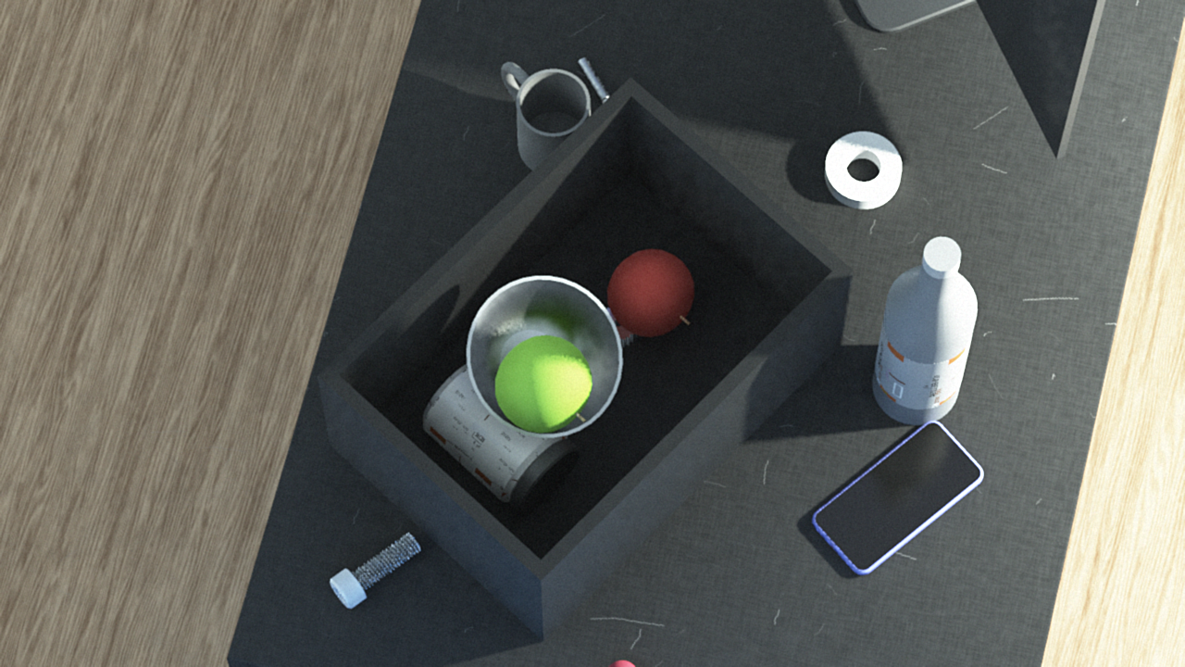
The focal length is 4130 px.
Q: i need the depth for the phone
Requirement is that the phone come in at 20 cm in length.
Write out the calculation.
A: True size ≈ 14.6 cm
Edge pixels: (834, 548), (960, 446)
Apparent size = √((960 − 834)² + (548 − 446)²) = 162 px
Distance from the camera = focal length × true size / apparent size = 4130 × 14.6 / 162 = 372.2 cm
